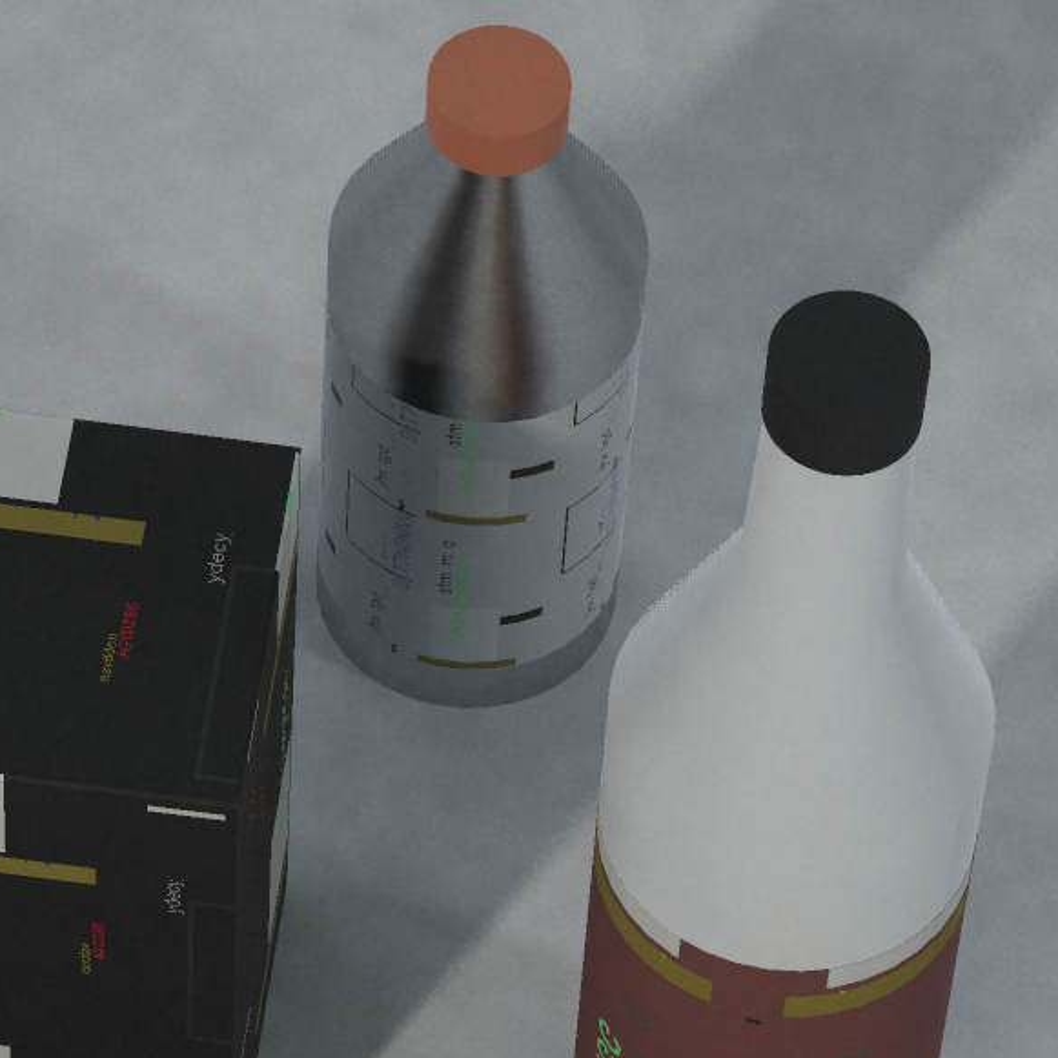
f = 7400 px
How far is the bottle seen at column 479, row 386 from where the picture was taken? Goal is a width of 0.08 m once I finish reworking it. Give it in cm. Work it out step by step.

Real size ≈ 6.7 cm
Endpoints: (324, 359), (636, 373)
Size in pixels = sqrt((636 - 324)^2 + (373 - 359)^2) = 312 px
Depth = focal length * real size / size in pixels = 7400 * 6.7 / 312 = 158.9 cm
